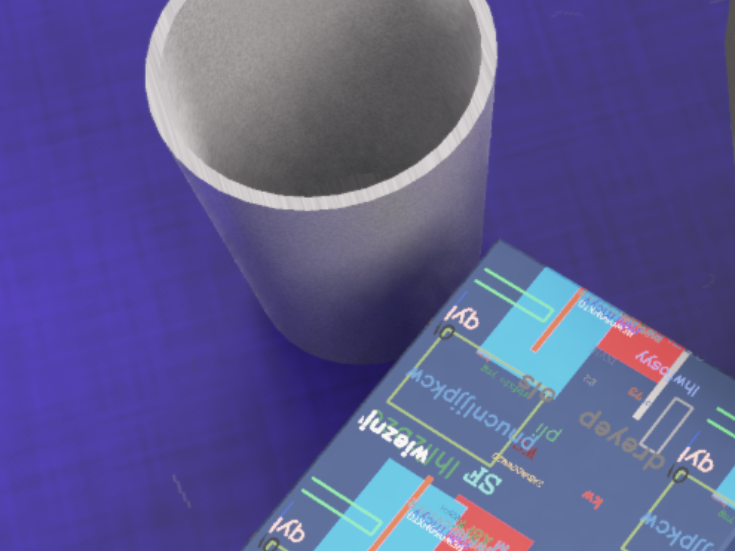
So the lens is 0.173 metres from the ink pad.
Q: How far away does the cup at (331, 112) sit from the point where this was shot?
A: 0.701 metres.
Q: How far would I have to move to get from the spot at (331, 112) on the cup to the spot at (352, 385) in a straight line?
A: 0.059 metres.
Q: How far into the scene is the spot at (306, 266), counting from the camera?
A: 0.65 metres.
